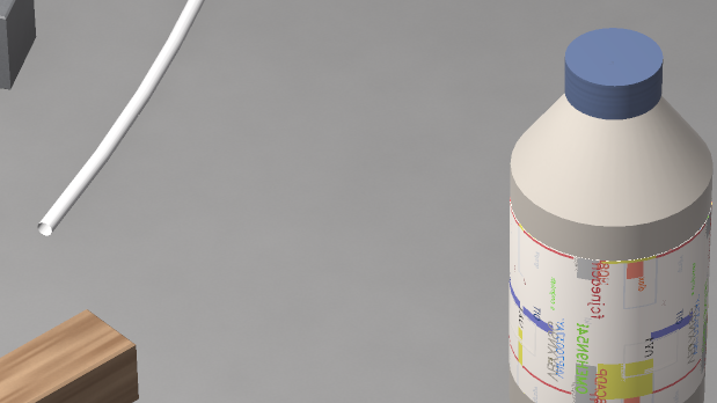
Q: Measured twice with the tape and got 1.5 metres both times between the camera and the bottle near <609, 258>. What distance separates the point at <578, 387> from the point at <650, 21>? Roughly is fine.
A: 0.2 metres
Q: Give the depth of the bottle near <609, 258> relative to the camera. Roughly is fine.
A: 1.5 metres
